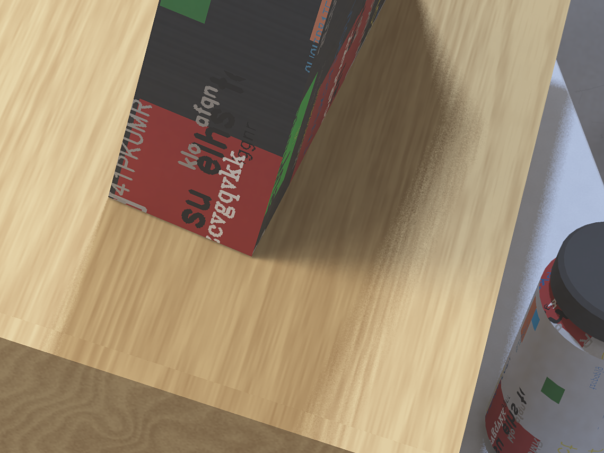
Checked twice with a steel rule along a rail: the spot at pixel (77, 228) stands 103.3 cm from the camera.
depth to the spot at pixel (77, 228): 103.3 cm
